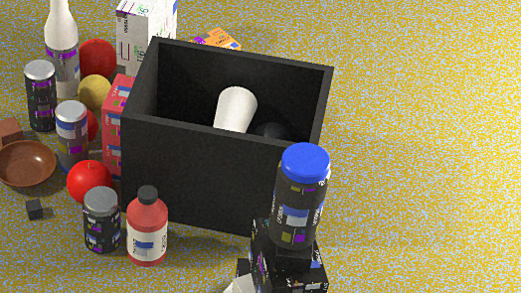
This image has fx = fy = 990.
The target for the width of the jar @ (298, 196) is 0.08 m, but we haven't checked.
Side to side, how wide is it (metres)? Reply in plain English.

That'd be about 0.06 m.

